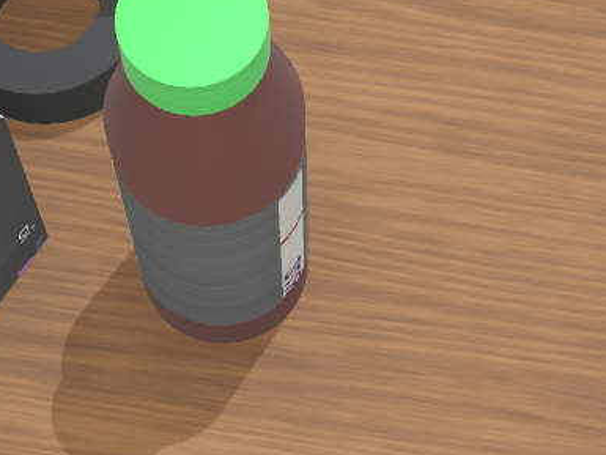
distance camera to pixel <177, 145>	38.7 centimetres
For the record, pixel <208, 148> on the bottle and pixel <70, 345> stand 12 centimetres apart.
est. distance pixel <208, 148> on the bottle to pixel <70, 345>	12 centimetres
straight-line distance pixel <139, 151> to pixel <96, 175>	11.4 centimetres
